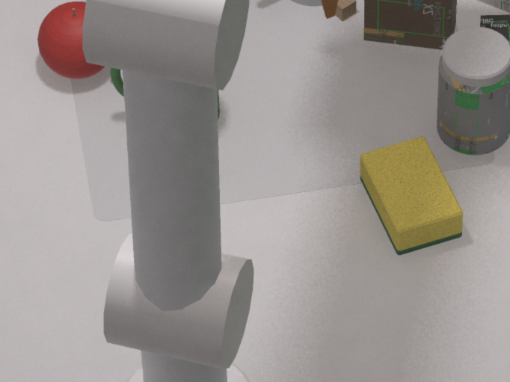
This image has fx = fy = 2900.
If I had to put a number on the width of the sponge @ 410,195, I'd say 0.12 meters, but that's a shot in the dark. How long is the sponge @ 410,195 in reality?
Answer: 0.11 meters.
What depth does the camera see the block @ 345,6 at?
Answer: 2.92 meters.
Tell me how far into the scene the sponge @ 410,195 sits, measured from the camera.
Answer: 2.73 meters.
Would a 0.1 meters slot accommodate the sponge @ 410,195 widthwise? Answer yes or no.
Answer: Yes.
